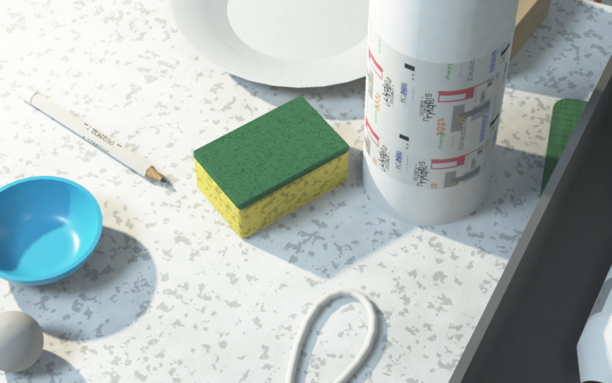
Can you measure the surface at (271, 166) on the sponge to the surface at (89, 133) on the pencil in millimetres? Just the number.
143
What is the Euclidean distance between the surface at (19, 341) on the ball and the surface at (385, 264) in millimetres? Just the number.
240
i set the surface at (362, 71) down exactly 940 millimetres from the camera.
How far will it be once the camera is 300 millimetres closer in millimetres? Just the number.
640
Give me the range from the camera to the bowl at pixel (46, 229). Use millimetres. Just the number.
872
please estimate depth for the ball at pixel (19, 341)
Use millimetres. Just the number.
782
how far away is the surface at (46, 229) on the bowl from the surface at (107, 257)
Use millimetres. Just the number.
47
